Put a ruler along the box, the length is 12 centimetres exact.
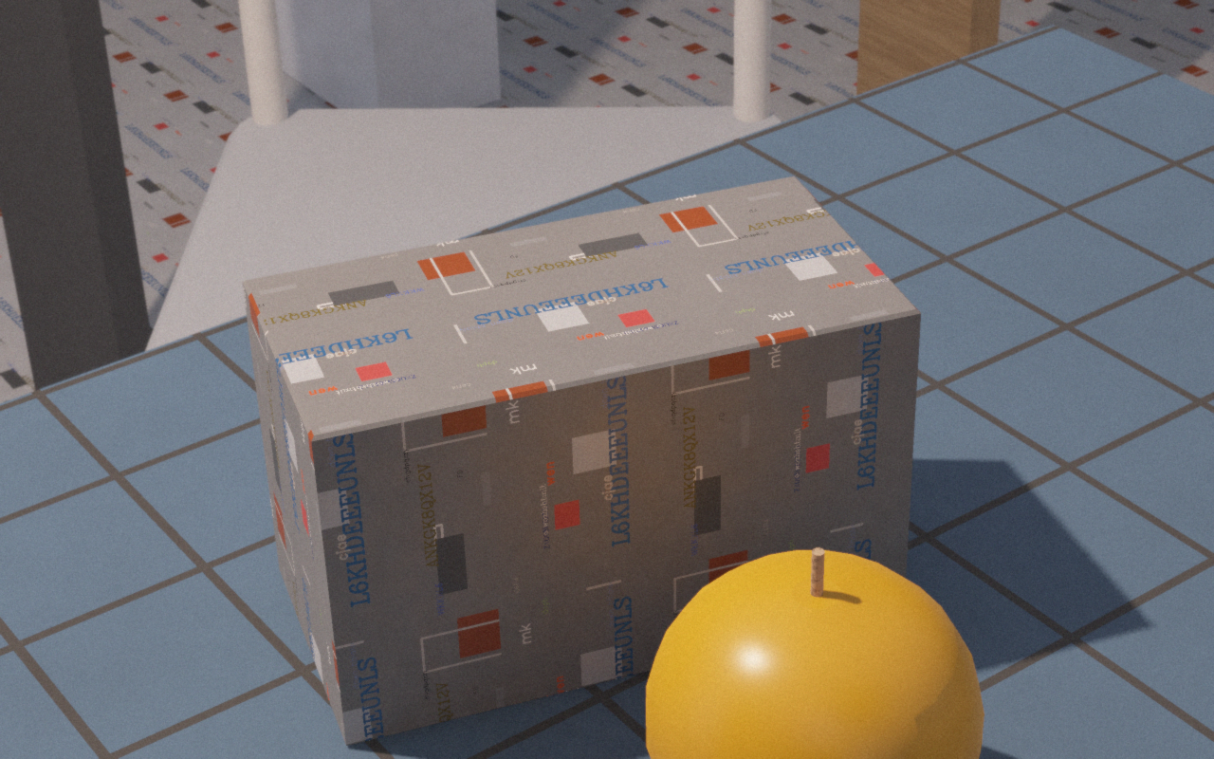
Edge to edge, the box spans 8.3 centimetres.
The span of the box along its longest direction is 12 centimetres.
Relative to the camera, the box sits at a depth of 37.8 centimetres.
